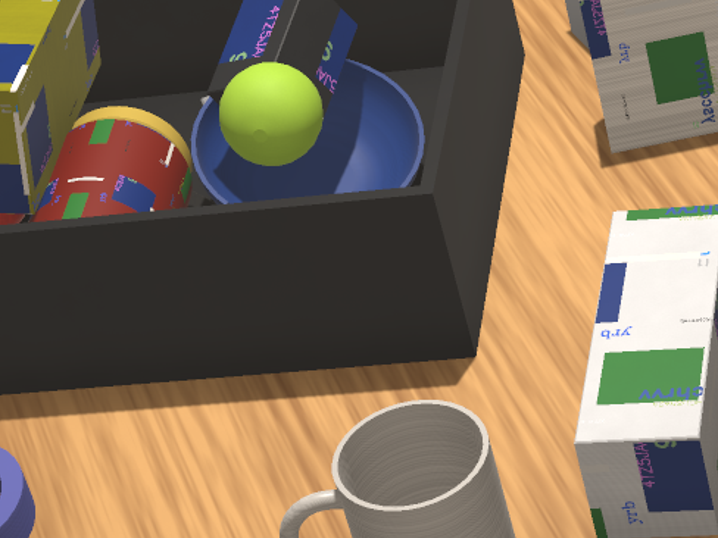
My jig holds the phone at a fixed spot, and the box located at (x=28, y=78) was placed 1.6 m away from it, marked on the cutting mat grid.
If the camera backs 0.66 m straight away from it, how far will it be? 2.26 m
